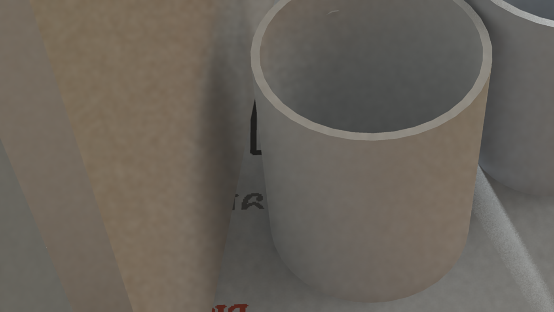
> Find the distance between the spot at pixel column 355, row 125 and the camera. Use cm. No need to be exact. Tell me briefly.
It's 42 centimetres away.
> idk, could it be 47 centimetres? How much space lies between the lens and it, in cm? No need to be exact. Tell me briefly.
It's roughly 42 centimetres from the lens.
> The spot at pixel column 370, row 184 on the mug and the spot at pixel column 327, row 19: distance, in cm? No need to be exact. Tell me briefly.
I get 7 centimetres.
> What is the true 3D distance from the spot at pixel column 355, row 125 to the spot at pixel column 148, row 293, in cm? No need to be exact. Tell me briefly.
My estimate is 16 centimetres.
